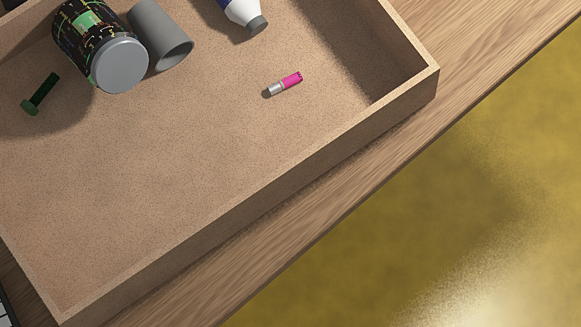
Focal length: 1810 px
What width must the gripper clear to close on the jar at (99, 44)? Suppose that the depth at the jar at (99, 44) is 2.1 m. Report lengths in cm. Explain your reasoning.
Distance from the camera = 210.0 cm (given)
Edges: (76, 66), (123, 22)
Apparent size = sqrt((123 - 76)^2 + (66 - 22)^2) = 64 px
Real size = distance from the camera * apparent size / focal length = 210.0 * 64 / 1810 = 7.4 cm
